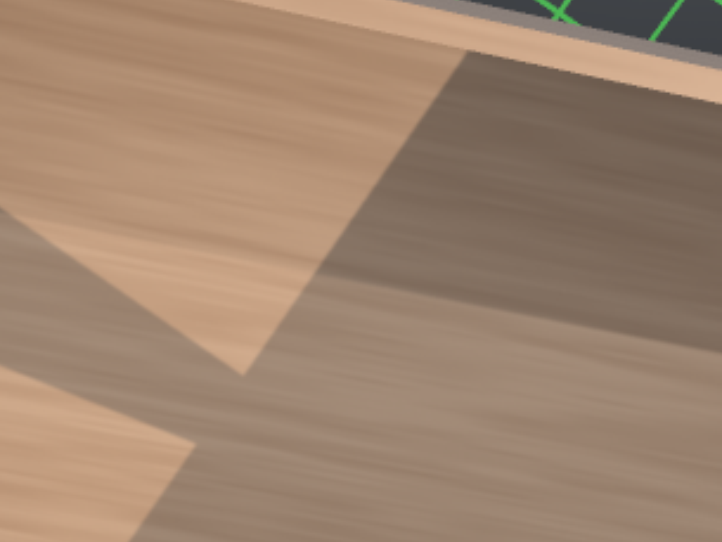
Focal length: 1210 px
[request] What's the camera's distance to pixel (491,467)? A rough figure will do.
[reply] Pixel (491,467) sits about 19 cm away.
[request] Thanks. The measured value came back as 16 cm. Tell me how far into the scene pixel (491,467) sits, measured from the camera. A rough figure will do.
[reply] According to the information above, 16 cm.
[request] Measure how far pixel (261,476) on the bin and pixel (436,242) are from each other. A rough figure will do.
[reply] 4 cm
